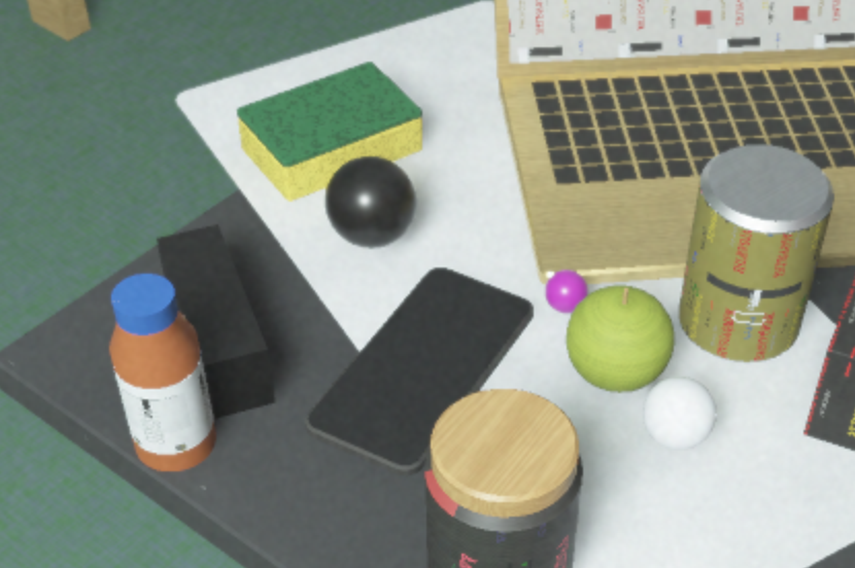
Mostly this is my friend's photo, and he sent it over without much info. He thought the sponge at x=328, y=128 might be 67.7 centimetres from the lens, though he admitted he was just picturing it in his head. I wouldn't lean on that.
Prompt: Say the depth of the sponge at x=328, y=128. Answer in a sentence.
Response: The sponge at x=328, y=128 sits 90.5 centimetres from the camera.

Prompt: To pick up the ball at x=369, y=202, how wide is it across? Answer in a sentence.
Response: The ball at x=369, y=202 has a width of 5.3 centimetres.

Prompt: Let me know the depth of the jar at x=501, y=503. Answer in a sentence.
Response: In camera coordinates, the jar at x=501, y=503 has a depth of 62.8 centimetres.

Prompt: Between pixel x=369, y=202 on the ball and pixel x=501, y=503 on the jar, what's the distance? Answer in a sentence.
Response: The segment joining pixel x=369, y=202 on the ball and pixel x=501, y=503 on the jar has a length of 28 centimetres.

